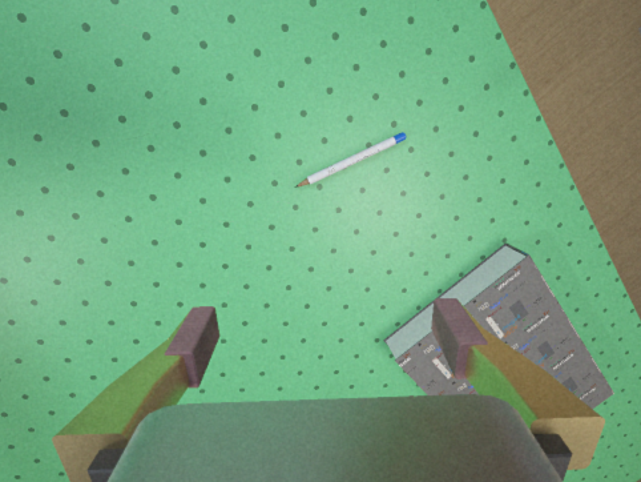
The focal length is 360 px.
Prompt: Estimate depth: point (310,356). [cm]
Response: Approx. 36.8 cm

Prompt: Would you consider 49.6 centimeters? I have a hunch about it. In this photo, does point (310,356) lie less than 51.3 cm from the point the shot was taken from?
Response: Yes

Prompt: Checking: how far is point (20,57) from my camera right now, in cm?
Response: Approx. 25 cm

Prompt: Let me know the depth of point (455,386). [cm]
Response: Approx. 36.8 cm

